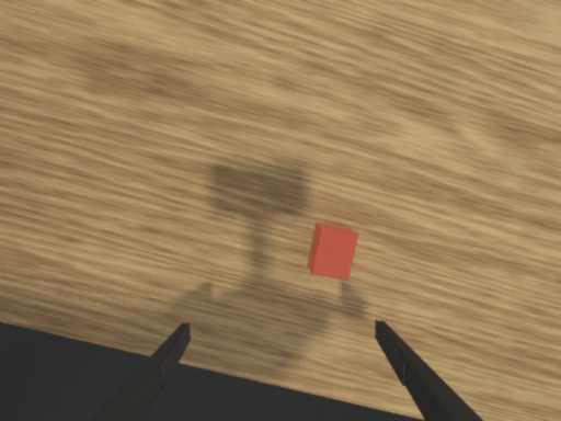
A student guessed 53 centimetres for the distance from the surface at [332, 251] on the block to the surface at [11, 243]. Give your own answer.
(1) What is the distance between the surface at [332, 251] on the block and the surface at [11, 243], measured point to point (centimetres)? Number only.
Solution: 28.3
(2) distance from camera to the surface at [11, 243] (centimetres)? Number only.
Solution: 24.2
